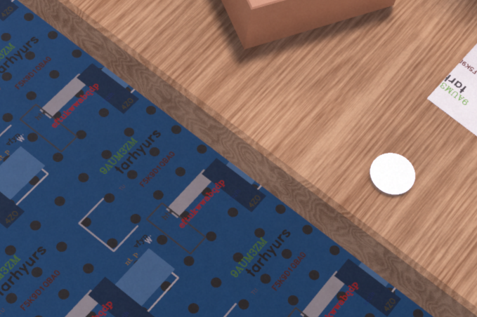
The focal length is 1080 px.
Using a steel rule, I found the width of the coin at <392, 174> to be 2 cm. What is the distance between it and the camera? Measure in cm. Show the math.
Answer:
Physical size ≈ 2.0 cm (given)
Edges: (371, 164), (412, 184)
Size in the image = √((412 - 371)² + (184 - 164)²) = 46 px
Depth = focal length · physical size / size in the image = 1080 · 2.0 / 46 = 47.0 cm
